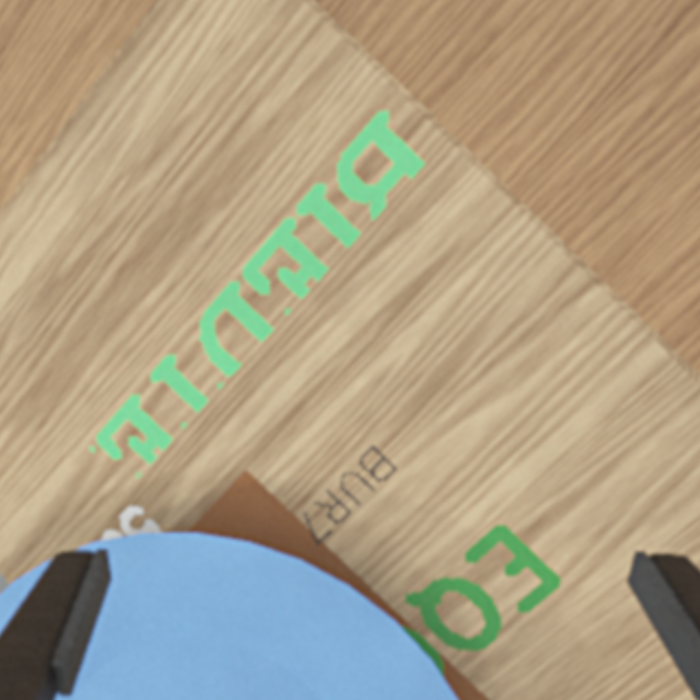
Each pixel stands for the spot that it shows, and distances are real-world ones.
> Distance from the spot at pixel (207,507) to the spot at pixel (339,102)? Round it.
About 12 centimetres.
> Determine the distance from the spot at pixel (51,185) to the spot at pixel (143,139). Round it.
About 3 centimetres.
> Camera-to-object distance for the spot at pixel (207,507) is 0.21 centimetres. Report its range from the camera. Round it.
About 22 centimetres, going by the photo. Is 0.21 centimetres a typo?
